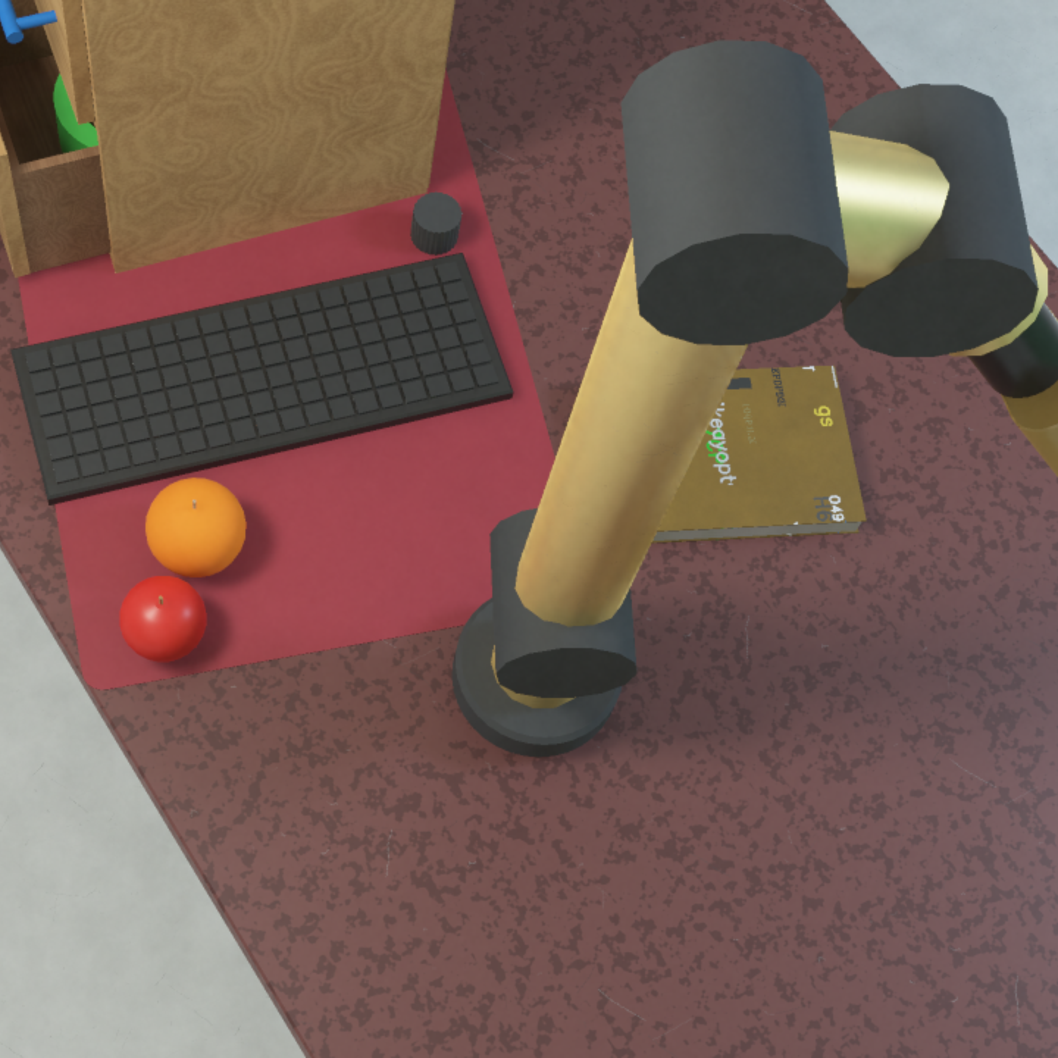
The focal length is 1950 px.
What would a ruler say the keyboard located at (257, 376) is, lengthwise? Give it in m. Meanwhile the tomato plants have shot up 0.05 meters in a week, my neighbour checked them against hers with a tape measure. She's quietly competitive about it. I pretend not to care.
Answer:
0.35
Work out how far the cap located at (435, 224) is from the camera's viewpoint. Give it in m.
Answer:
1.52
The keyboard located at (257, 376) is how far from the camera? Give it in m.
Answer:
1.46
